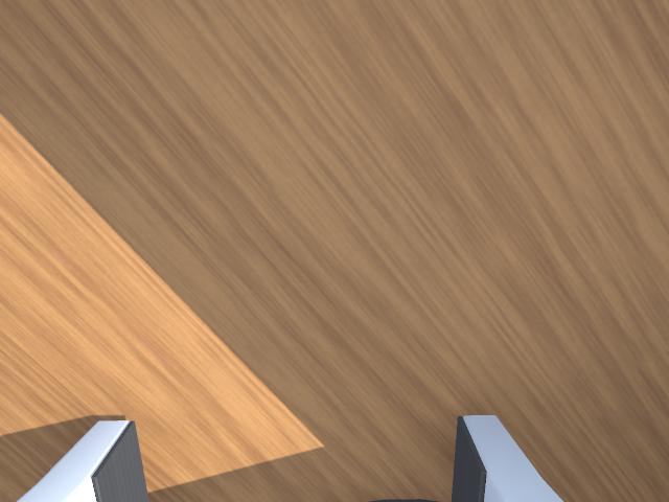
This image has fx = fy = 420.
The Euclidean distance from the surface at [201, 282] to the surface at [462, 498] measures 6.7 centimeters.
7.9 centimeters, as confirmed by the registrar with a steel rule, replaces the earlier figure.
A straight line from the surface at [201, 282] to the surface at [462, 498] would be 7.9 centimeters long.
